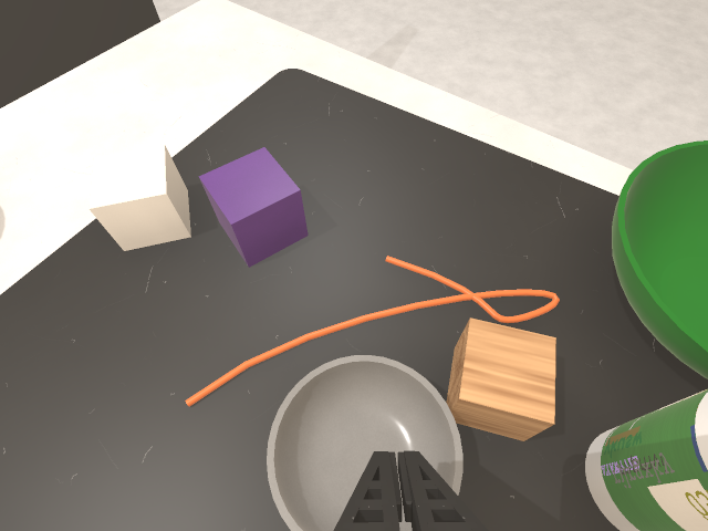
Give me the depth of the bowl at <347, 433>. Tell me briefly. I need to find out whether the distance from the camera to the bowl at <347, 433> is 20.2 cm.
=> The bowl at <347, 433> has a depth from the camera of 19.8 cm.
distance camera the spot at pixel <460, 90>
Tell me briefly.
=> Along the camera's viewing axis, the spot at pixel <460, 90> is 140.3 cm out.
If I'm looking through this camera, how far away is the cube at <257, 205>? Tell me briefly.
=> The z-distance from the camera to the cube at <257, 205> is 22.4 cm.
